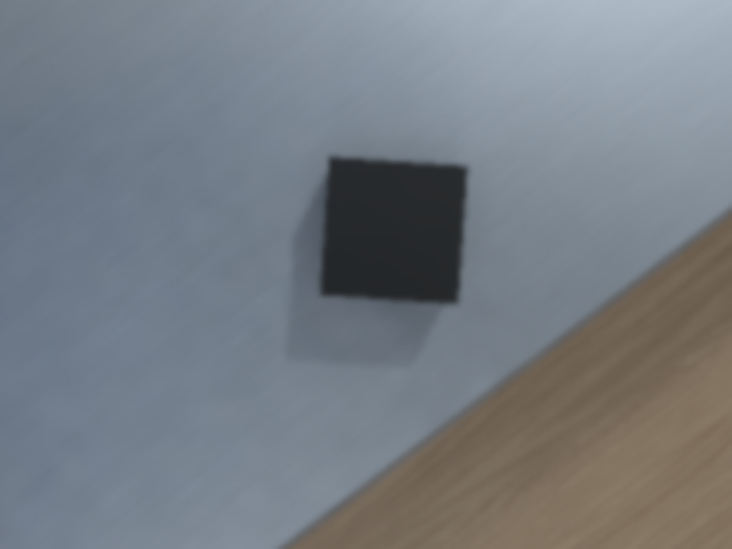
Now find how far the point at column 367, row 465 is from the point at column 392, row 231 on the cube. about 5.8 centimeters
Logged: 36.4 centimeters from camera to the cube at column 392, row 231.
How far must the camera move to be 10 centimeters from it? 26.4 centimeters
